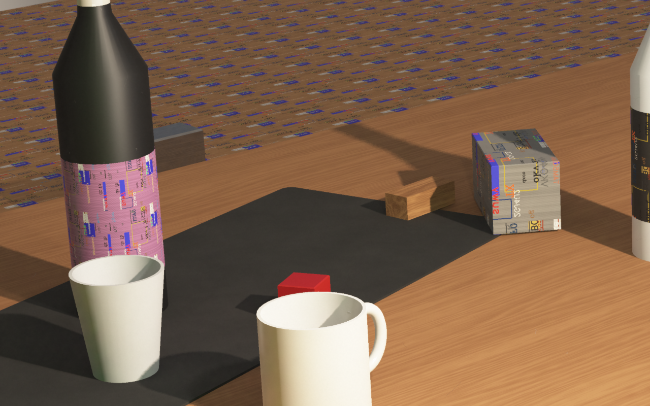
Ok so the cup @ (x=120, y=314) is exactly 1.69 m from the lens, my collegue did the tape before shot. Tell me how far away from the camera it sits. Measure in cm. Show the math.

Depth ≈ 169.0 cm (as stated)
So the depth is 169.0 cm.
